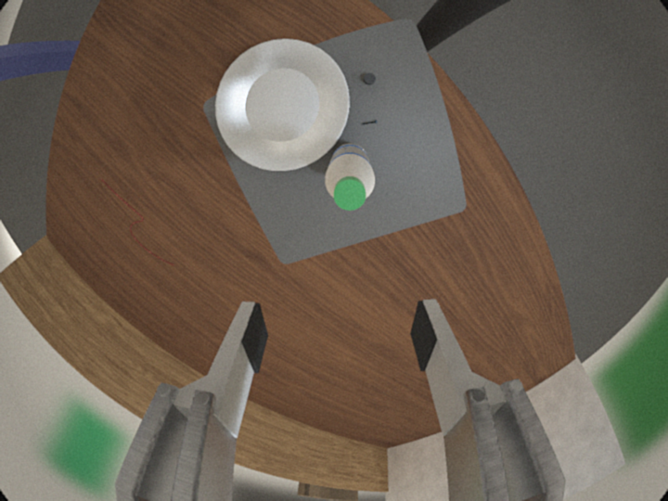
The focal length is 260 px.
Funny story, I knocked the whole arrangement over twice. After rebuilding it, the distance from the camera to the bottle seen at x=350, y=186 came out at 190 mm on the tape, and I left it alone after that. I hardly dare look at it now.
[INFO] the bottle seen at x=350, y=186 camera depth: 190 mm
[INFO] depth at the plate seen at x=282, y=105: 279 mm
